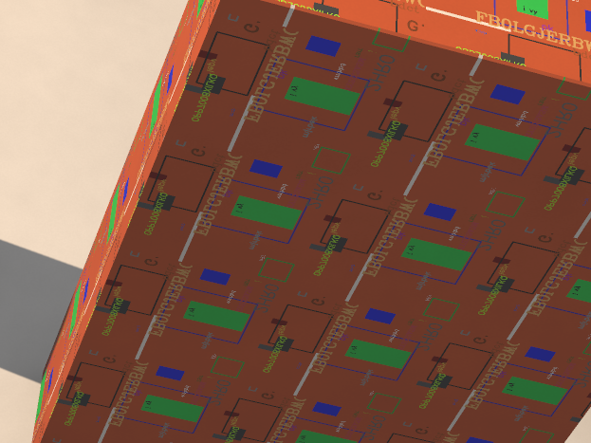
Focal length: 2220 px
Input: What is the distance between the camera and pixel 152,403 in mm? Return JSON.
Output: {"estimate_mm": 836}
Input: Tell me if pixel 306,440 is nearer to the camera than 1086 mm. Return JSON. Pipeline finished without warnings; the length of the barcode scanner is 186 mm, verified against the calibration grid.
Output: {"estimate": true}
